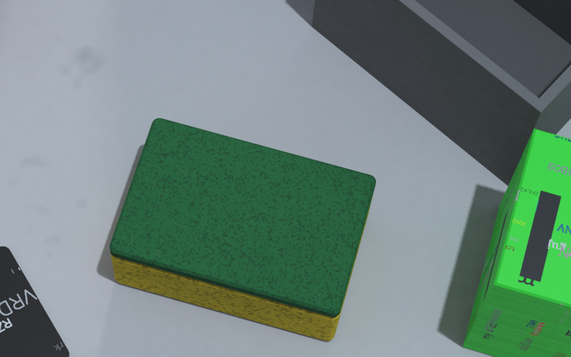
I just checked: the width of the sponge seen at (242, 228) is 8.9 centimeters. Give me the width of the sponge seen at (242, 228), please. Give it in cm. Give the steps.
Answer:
Real size = 8.9 cm, as given
So the width is 8.9 cm.
